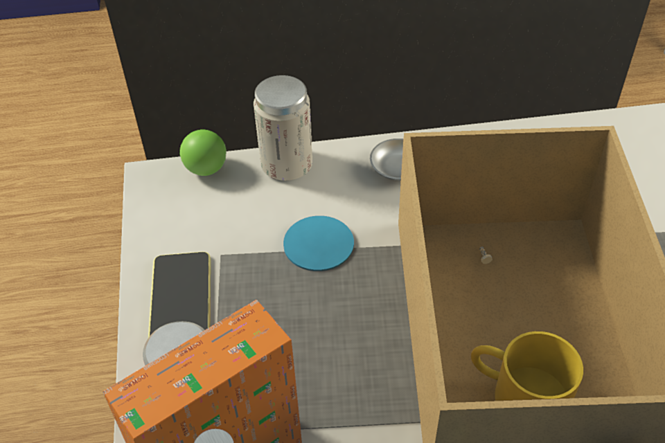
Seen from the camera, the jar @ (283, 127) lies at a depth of 43.7 inches.
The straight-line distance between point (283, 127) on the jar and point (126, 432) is 20.1 inches.
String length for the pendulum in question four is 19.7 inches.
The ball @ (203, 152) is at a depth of 45.6 inches.
